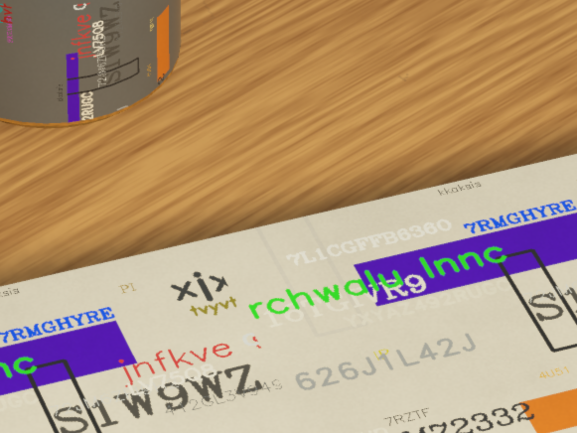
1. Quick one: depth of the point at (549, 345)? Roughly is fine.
Around 0.95m.
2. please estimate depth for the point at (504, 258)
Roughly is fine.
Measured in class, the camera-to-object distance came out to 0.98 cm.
0.98 cm can't be right. It looks like about 0.98m.
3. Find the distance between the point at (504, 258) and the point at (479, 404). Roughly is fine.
Around 0.05m.
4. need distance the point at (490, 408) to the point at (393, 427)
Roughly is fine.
Around 0.02m.
